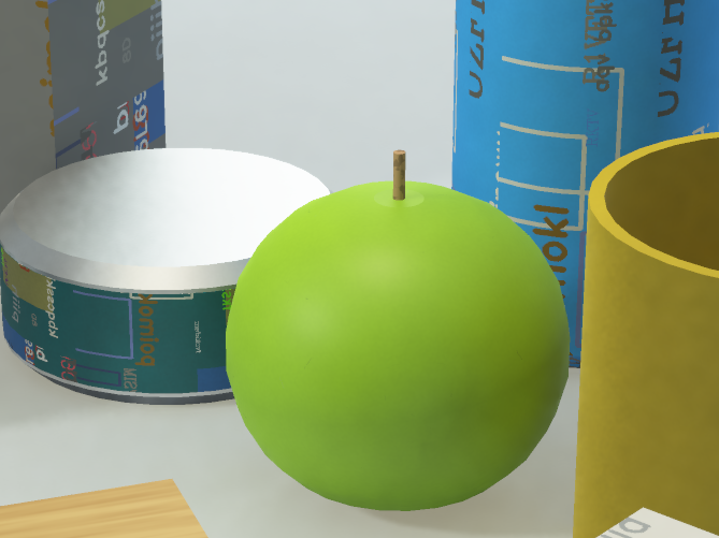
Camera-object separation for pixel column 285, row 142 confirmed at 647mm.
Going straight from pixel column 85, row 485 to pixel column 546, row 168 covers 113mm.
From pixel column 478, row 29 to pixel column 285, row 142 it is 152mm.
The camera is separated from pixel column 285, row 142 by 647mm.
